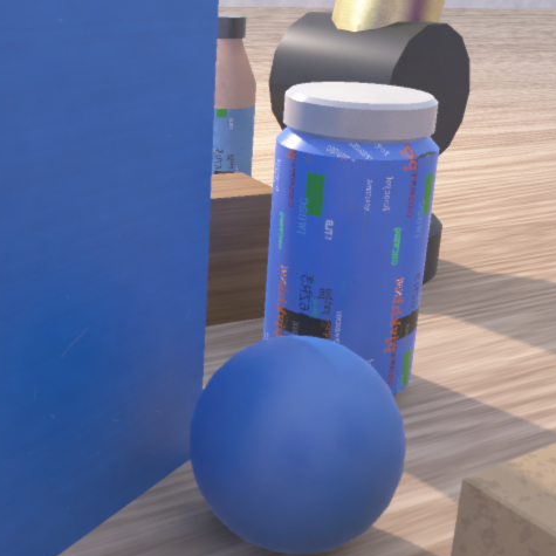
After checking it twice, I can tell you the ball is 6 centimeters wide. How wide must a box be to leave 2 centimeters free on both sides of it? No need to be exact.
10 centimeters
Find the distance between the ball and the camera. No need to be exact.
24 centimeters
